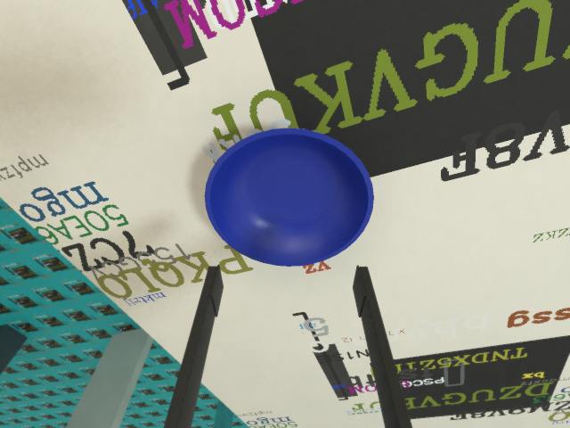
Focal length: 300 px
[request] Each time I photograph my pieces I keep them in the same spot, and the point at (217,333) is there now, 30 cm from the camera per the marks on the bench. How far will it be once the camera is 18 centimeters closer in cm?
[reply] It works out to 12 centimeters.
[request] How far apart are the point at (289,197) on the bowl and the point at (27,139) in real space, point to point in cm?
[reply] 15.8 centimeters
